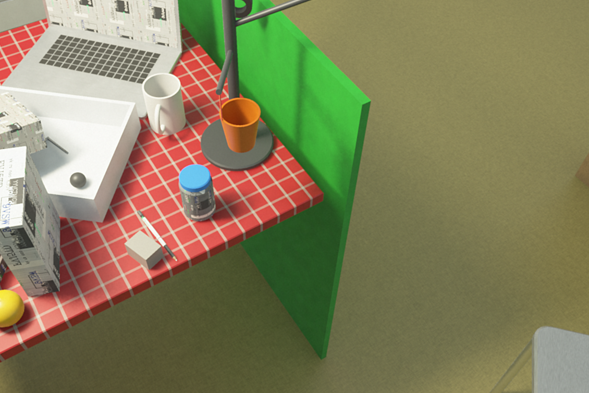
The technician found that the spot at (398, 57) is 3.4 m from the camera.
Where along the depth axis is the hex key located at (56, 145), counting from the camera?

~1.516 m

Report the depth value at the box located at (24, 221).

~1.105 m

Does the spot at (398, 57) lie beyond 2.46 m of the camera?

Yes

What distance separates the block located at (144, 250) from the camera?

~1.3 m

